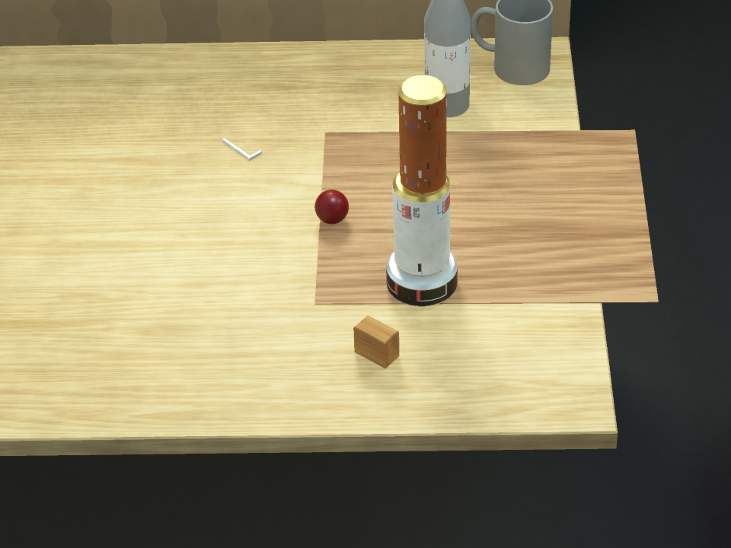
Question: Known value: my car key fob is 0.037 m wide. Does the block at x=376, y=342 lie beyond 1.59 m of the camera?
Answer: yes

